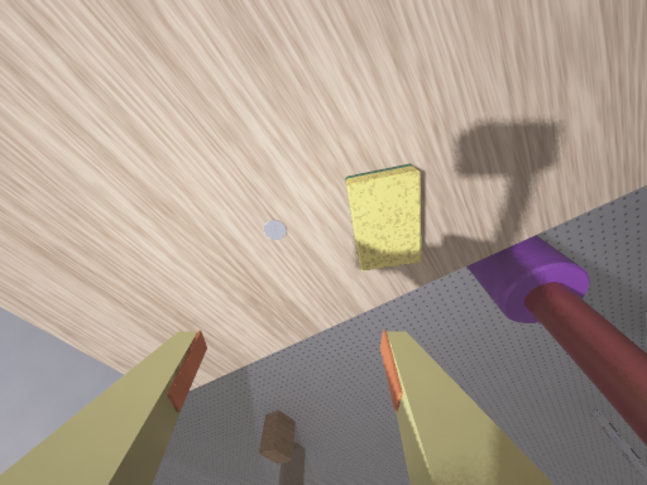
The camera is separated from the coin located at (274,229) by 26.1 cm.
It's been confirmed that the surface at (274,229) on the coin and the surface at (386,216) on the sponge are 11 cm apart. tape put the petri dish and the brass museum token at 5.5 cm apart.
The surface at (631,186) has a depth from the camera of 24 cm.
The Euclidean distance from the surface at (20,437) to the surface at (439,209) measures 65.6 cm.
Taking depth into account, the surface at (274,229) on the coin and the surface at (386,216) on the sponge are 11 cm apart.
